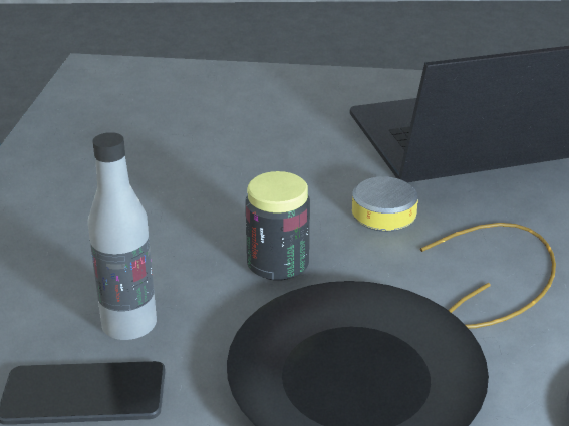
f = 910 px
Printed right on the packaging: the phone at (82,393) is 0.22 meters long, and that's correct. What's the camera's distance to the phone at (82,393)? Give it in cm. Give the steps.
Physical size = 22.0 cm (from the question)
Edge pixels: (2, 395), (163, 389)
Apparent size = sqrt((163 - 2)^2 + (395 - 389)^2) = 161 px
Distance from the camera = focal length * physical size / apparent size = 910 * 22.0 / 161 = 124.3 cm
